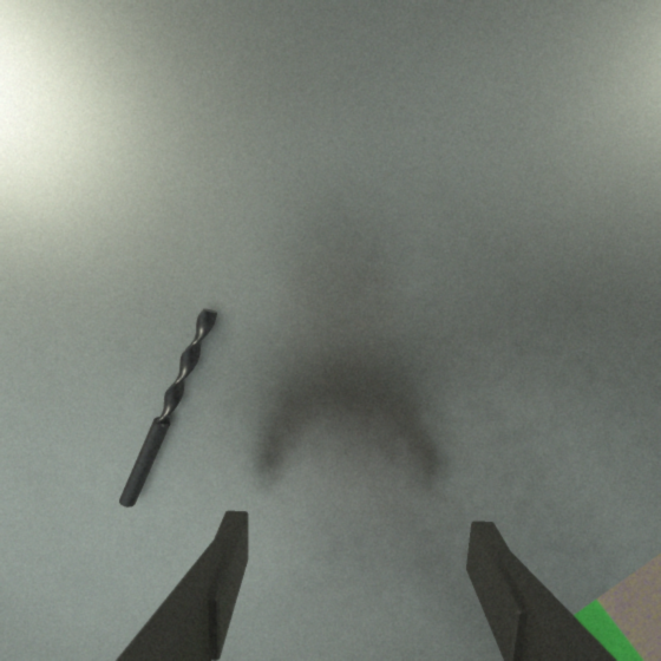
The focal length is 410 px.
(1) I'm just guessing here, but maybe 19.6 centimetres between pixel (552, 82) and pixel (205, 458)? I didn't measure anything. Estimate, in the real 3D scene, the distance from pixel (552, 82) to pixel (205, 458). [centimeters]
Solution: approx. 15.8 centimetres
